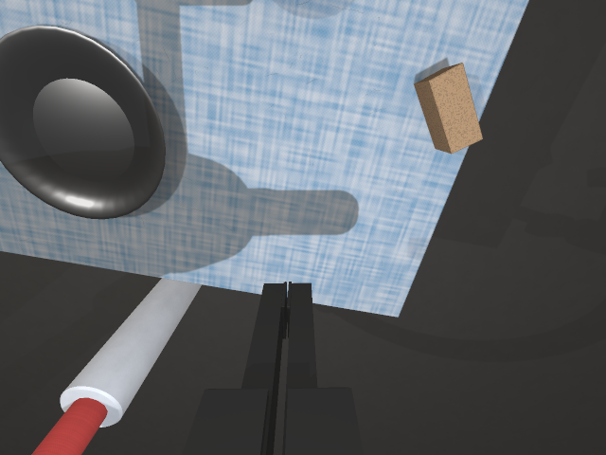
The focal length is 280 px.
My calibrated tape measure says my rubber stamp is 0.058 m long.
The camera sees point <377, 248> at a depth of 0.318 m.
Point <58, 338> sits 1.314 m from the camera.
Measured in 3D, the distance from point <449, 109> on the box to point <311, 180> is 0.136 m.
